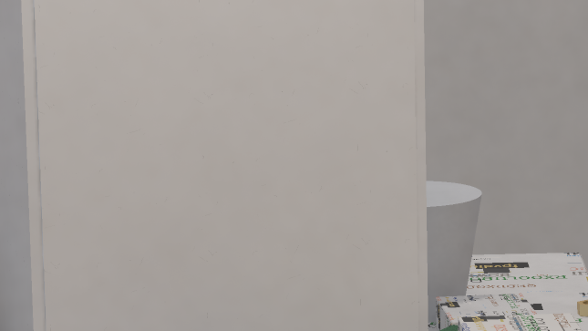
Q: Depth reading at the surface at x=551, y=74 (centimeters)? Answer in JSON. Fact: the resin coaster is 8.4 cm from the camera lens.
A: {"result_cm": 456}
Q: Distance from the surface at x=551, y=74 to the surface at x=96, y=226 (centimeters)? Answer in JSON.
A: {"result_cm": 215}
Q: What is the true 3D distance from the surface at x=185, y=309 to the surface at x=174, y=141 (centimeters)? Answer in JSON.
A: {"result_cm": 12}
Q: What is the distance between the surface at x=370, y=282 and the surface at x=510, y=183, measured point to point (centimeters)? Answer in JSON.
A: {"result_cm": 207}
